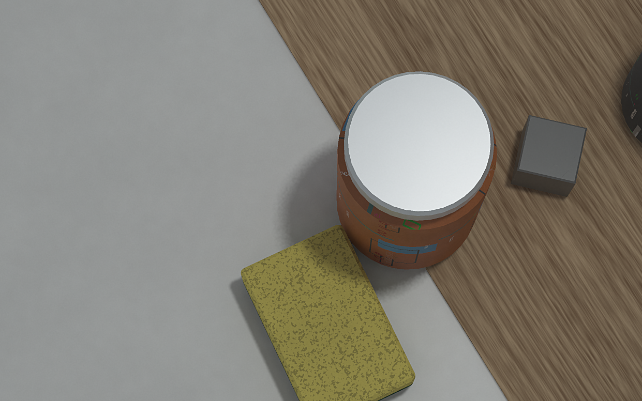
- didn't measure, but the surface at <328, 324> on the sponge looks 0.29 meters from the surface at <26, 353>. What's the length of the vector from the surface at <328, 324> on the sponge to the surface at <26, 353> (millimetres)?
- 180 mm
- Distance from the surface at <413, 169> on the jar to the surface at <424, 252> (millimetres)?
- 88 mm
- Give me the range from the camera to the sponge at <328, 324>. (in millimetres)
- 909 mm
